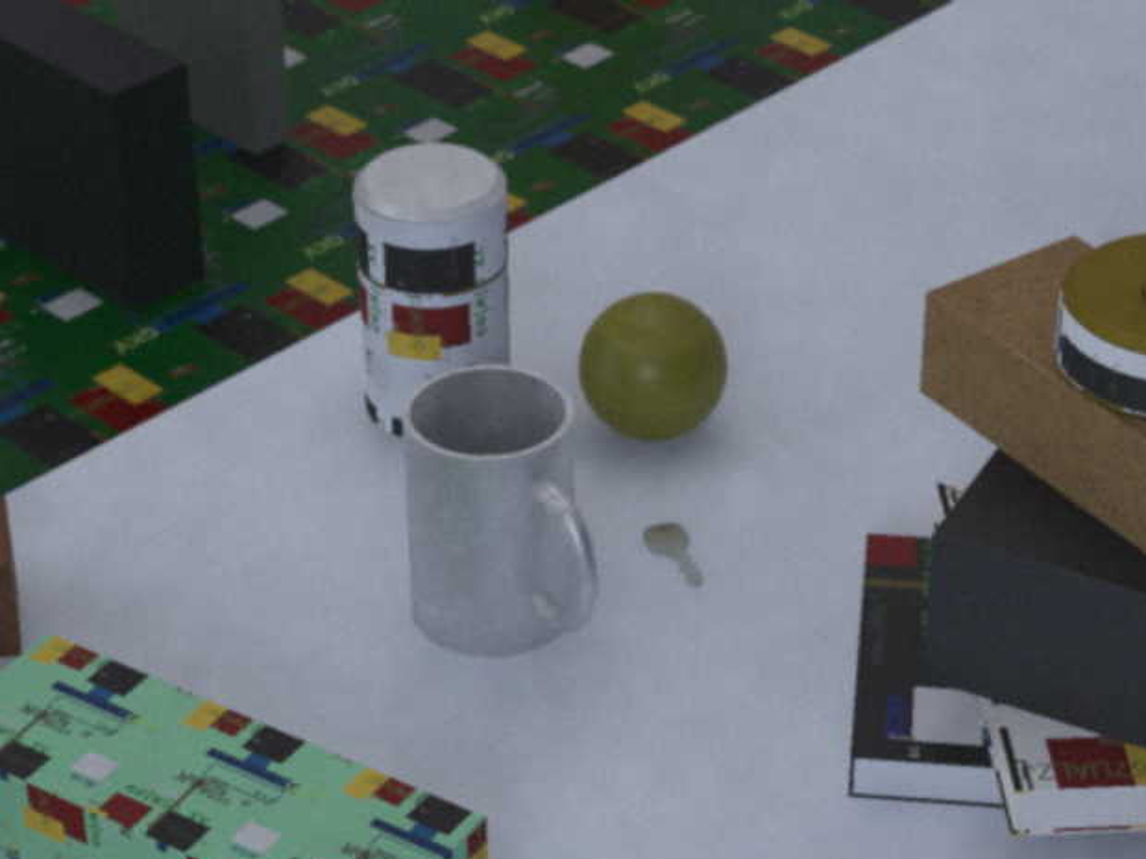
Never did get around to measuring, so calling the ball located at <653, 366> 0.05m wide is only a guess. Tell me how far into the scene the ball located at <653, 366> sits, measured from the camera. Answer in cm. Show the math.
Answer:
Real size ≈ 6.5 cm
Edge pixels: (579, 366), (727, 366)
Apparent size = 727 − 579 = 148 px
Focal length ≈ 3140 px
Distance = focal length × real size ÷ apparent size = 3140 × 6.5 ÷ 148 = 137.9 cm
